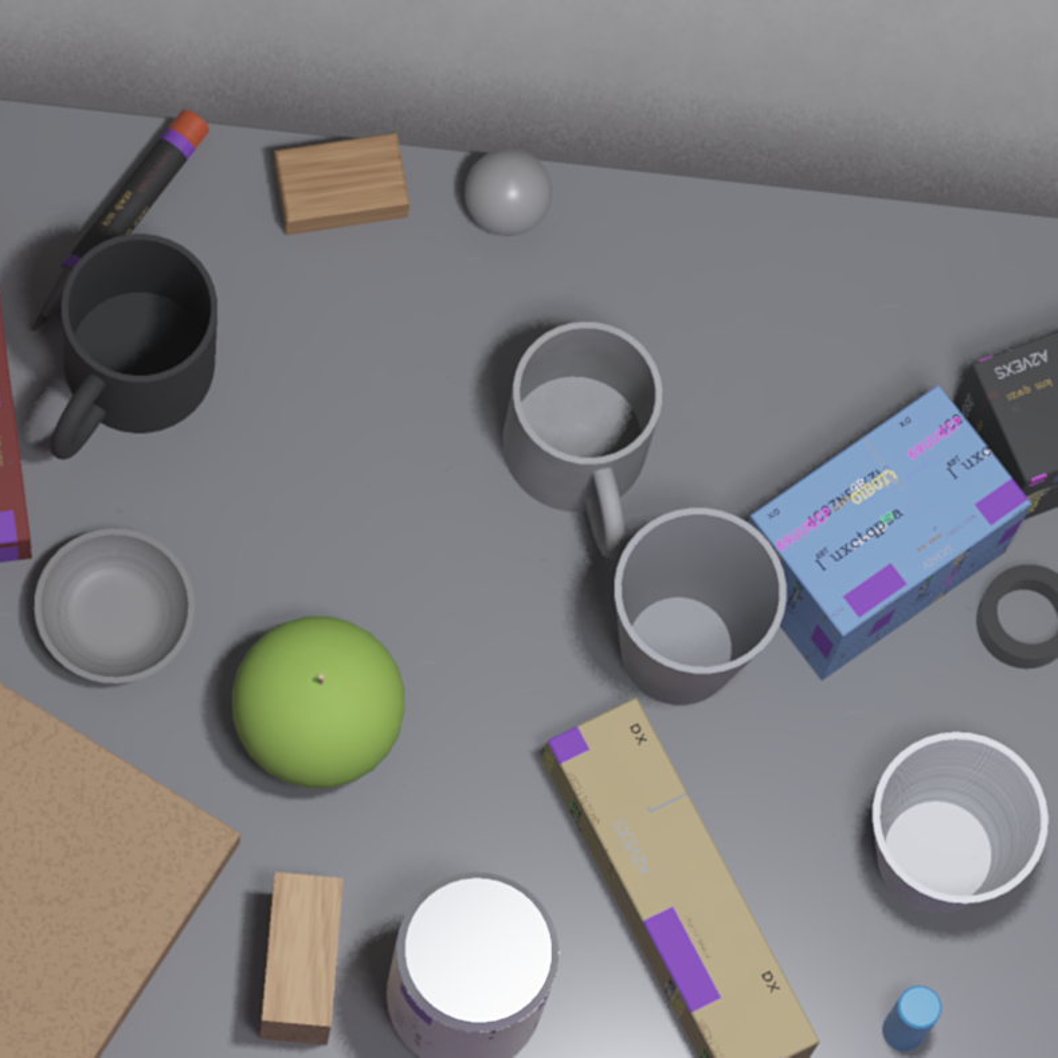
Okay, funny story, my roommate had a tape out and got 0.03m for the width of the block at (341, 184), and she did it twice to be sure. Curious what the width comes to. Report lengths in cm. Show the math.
True size ≈ 3.0 cm (given)
There's nothing to calculate: the width is 3.0 cm.
